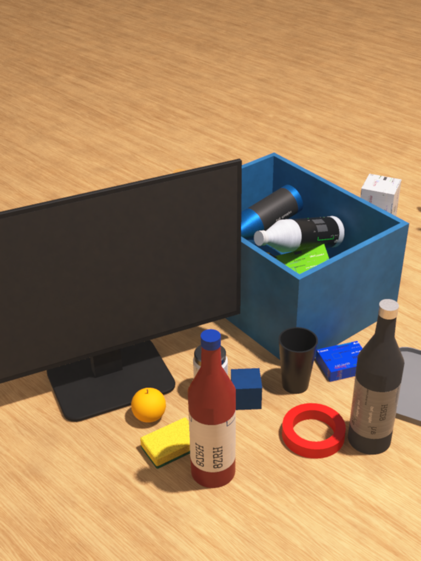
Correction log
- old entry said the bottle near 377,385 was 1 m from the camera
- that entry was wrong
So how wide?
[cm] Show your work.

Distance: about 131.9 cm
Edges: (355, 373), (401, 380)
Apparent size = sqrt((401 - 355)^2 + (380 - 373)^2) = 47 px
Focal length: about 800 px
Actual size = distance * apparent size / focal length = 131.9 * 47 / 800 = 7.7 cm
